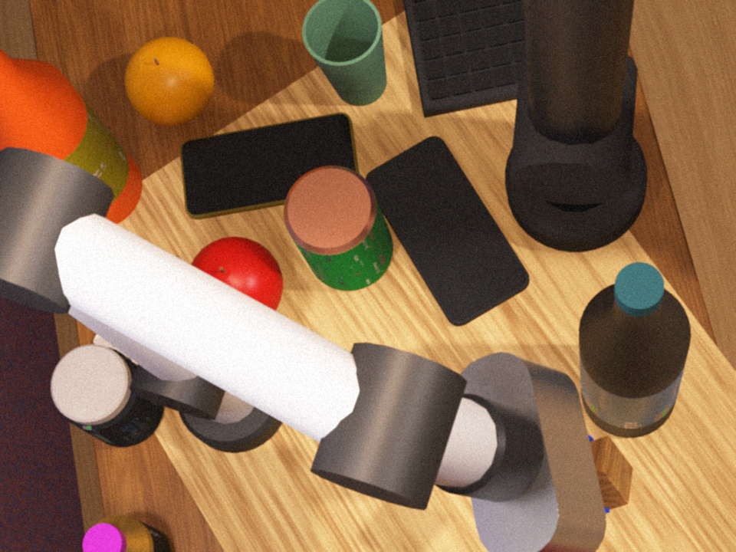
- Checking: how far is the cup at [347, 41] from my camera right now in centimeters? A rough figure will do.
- Roughly 127cm.
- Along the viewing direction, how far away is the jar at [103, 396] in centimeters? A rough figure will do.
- Close to 114cm.
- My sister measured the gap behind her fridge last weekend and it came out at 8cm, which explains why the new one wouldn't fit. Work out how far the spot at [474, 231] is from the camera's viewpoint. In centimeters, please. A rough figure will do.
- That's 123cm.
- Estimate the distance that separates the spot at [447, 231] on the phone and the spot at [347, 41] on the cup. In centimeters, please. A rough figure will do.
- Just about 19cm.
